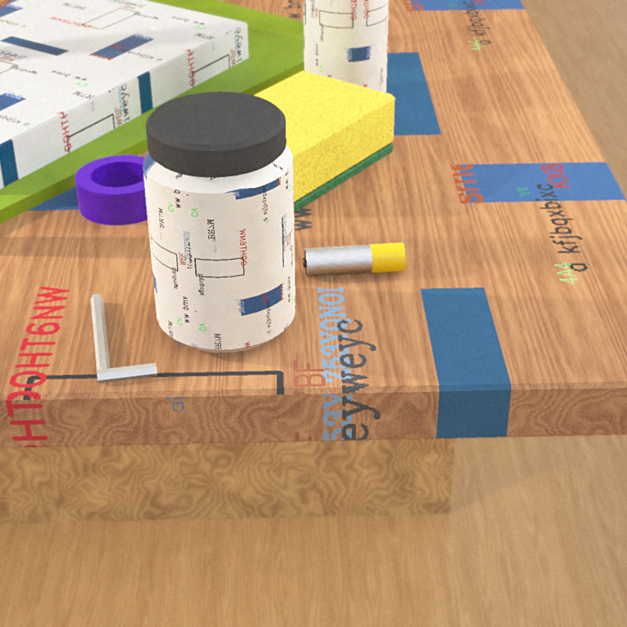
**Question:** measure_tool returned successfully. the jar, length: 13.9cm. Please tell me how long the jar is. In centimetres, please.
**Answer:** 13.9cm

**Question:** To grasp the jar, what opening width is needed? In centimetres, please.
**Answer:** 7.6cm

